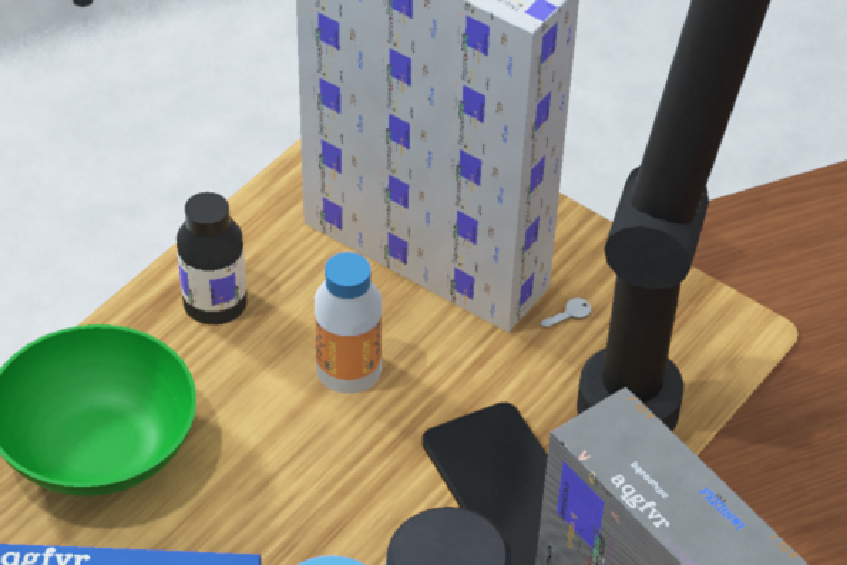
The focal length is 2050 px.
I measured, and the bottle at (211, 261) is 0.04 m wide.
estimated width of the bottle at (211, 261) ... 0.04 m
